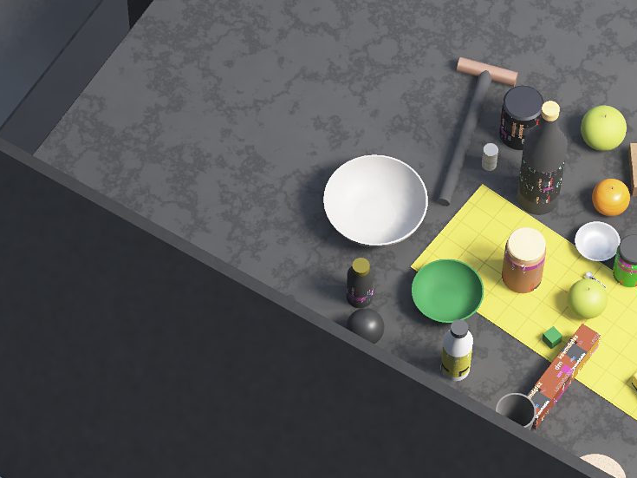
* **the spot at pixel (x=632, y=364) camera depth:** 5.2 meters
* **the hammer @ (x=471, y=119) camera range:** 5.4 meters
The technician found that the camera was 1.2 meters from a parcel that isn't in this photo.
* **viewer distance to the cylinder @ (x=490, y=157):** 5.3 meters
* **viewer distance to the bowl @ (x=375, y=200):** 5.3 meters
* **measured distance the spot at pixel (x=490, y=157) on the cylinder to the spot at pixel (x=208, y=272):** 0.8 meters
